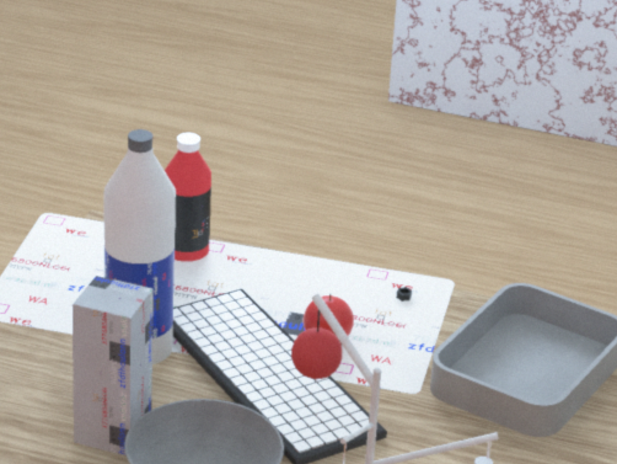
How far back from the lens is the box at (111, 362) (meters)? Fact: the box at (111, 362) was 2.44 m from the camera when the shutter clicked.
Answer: 2.44
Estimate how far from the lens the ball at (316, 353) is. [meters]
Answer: 2.26
